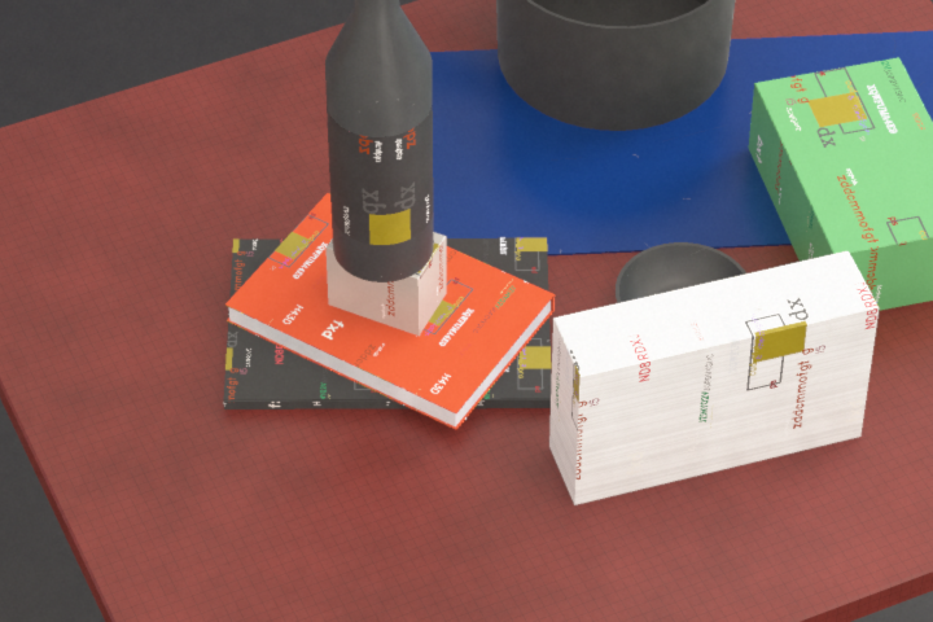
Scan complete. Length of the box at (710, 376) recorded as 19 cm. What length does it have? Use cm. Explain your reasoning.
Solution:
True span = 19.0 cm, as given
Answer: 19.0 cm
